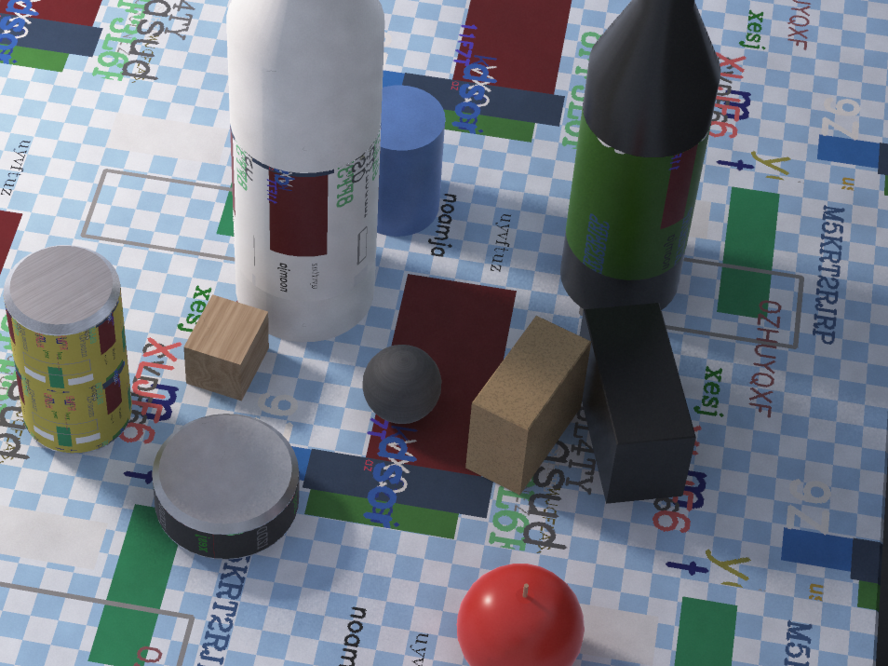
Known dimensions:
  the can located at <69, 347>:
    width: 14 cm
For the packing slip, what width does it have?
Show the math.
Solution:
Physical size ≈ 14.0 cm (as stated)
No estimate is needed, so the answer is 14.0 cm.
